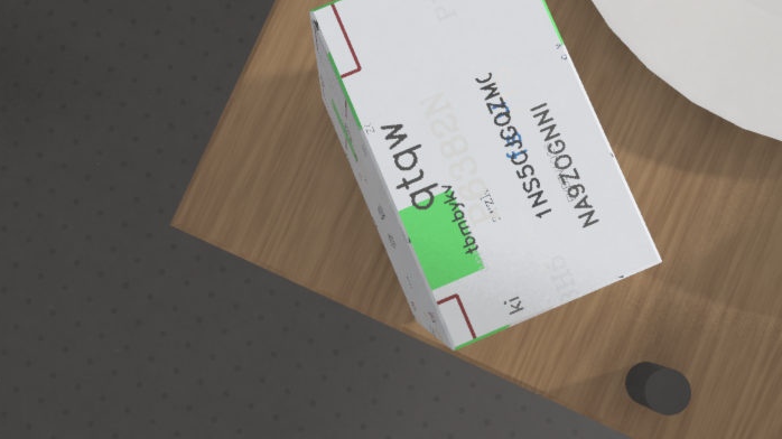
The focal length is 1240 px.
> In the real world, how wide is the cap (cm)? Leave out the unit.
1.6
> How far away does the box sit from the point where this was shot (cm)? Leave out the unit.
30.7
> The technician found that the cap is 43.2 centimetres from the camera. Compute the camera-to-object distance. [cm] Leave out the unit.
43.2
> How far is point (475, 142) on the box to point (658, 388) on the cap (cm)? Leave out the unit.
17.2
